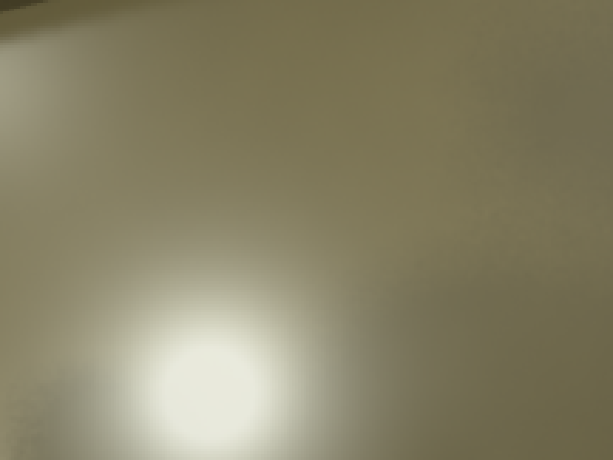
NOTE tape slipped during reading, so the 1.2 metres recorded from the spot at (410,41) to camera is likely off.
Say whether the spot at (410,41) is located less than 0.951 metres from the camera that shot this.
Yep
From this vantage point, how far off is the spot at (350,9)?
0.245 metres
